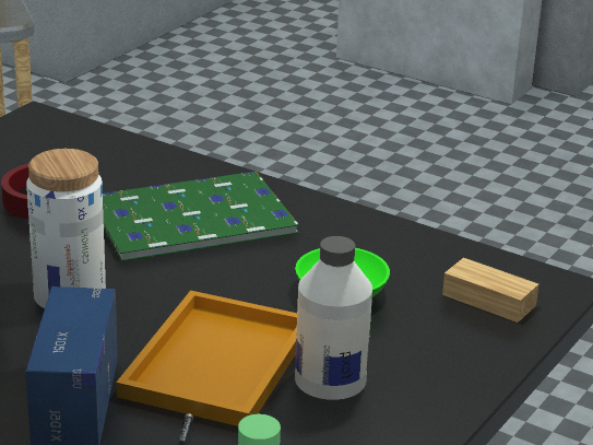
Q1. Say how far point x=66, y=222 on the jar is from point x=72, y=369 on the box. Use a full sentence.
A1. In the real scene, point x=66, y=222 on the jar and point x=72, y=369 on the box are separated by 203 mm, point to point.

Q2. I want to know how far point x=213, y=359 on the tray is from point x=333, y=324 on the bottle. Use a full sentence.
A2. The segment joining point x=213, y=359 on the tray and point x=333, y=324 on the bottle has a length of 141 mm.

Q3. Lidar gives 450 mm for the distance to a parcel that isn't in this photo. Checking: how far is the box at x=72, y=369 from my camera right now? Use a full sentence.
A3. The depth at the box at x=72, y=369 is 1196 mm.

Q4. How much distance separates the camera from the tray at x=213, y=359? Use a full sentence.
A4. Along the camera's viewing axis, the tray at x=213, y=359 is 1348 mm out.

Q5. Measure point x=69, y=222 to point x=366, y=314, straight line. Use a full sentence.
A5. As the crow flies, point x=69, y=222 to point x=366, y=314 is 292 mm.

